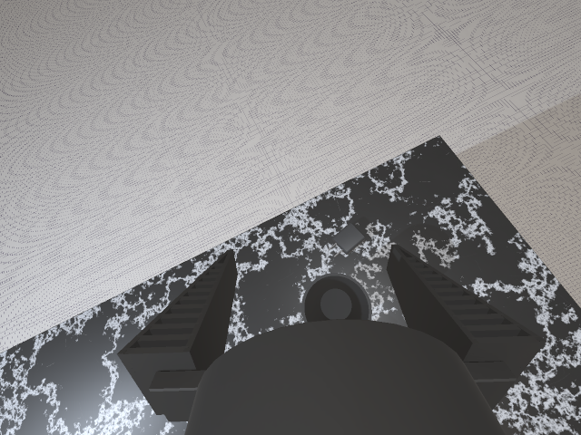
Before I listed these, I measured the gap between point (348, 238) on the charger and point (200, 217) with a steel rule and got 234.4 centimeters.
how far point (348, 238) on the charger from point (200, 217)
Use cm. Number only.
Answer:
234.4
